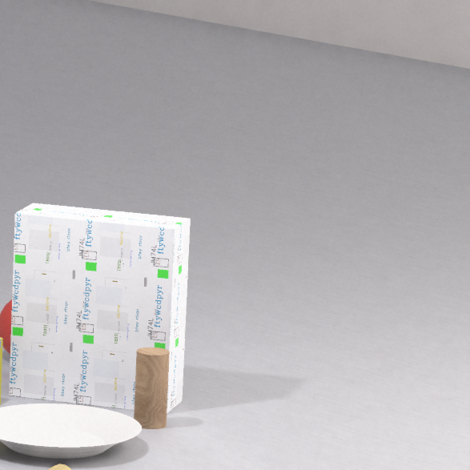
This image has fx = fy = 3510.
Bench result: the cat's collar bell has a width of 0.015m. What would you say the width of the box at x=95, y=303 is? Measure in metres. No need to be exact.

About 0.2m

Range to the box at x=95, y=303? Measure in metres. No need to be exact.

About 3.7m

